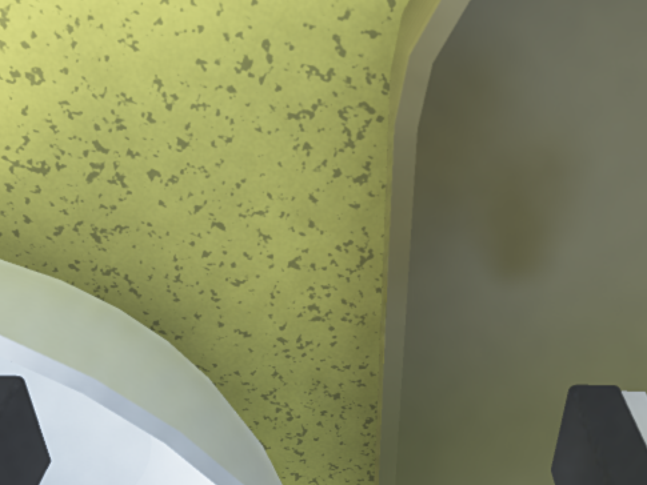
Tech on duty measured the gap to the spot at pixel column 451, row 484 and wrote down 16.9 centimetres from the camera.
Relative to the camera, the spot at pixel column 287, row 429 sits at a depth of 16.7 centimetres.
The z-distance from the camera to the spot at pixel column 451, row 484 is 16.9 centimetres.
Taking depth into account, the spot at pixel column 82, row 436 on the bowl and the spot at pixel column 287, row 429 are 5.1 centimetres apart.
